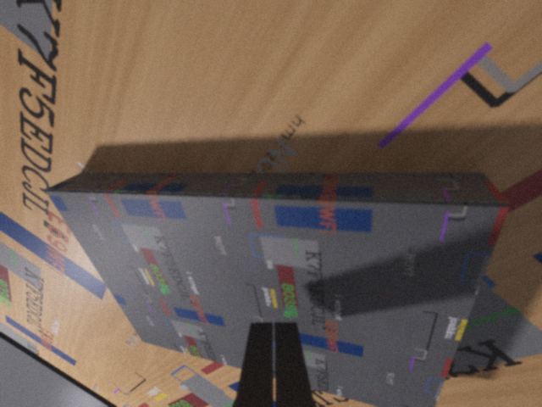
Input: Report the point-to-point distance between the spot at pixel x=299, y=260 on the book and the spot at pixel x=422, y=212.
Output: ~45 mm
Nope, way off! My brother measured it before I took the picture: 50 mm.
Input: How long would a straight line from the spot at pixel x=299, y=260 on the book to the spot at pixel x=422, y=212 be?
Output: 50 mm
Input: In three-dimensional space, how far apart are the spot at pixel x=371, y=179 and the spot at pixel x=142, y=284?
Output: ~146 mm
